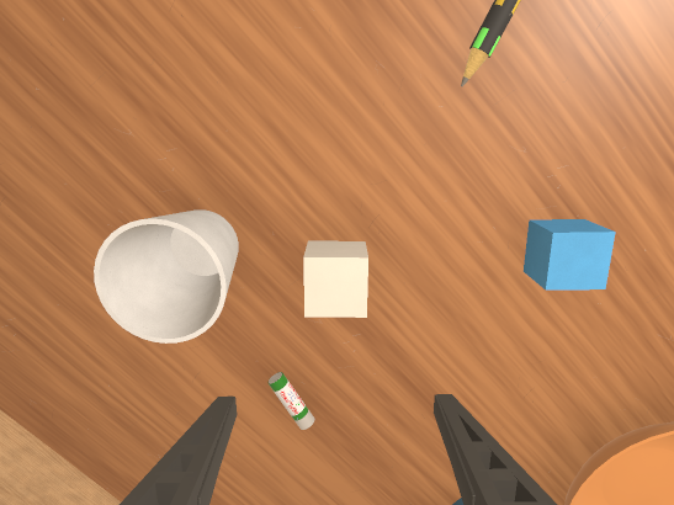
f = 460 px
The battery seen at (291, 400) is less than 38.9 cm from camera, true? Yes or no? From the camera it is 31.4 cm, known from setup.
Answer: Yes.
